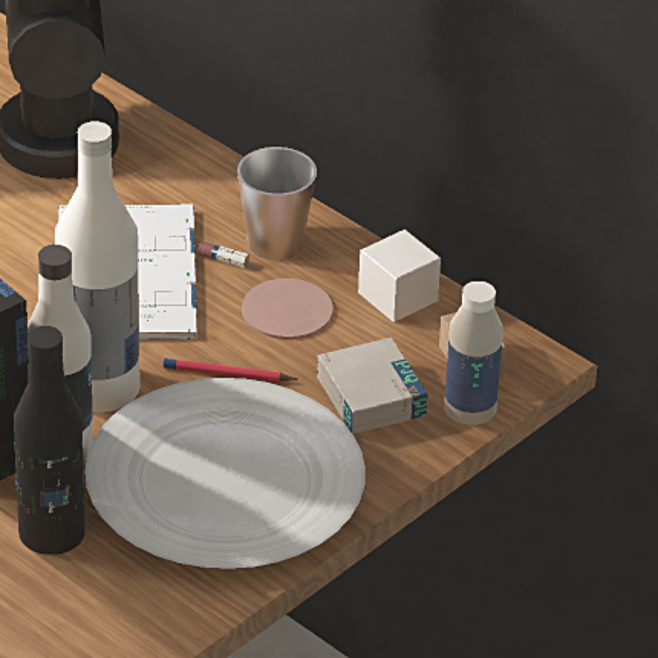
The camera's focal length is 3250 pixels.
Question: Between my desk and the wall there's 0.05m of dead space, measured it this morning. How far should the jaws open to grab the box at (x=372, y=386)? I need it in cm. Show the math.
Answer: Distance from the camera ~ 305.3 cm
Endpoints: (330, 396), (413, 375)
Size in the image = sqrt((413 - 330)**2 + (396 - 375)**2) = 86 px
True size = distance from the camera * size in the image / focal length = 305.3 * 86 / 3250 = 8.1 cm
